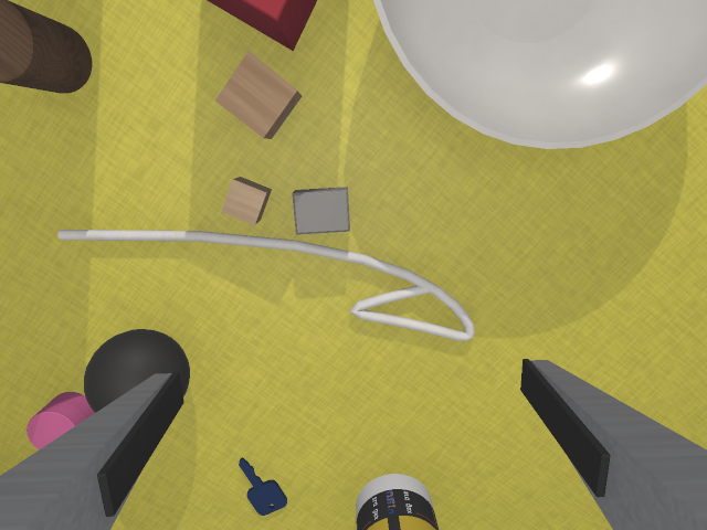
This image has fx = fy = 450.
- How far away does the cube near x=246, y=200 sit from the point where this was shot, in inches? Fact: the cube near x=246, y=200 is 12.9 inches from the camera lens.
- 12.9 inches
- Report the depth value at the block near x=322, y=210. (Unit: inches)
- 13 inches
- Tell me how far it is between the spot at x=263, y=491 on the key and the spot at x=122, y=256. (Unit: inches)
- 9.8 inches
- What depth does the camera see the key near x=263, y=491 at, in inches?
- 16.6 inches
